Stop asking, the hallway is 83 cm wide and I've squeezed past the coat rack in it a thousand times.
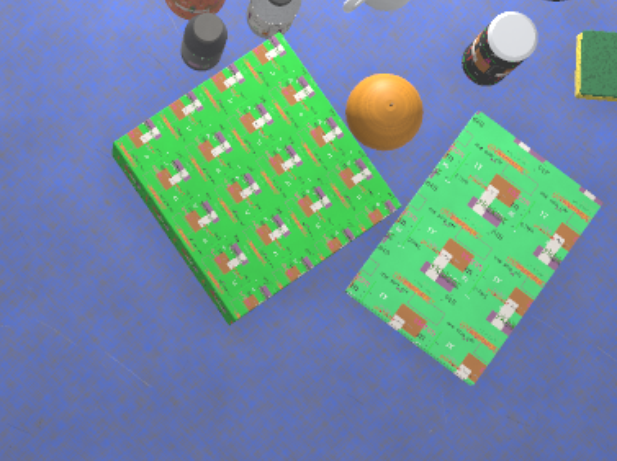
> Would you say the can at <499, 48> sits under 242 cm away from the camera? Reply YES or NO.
YES
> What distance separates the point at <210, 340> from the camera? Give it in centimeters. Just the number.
184
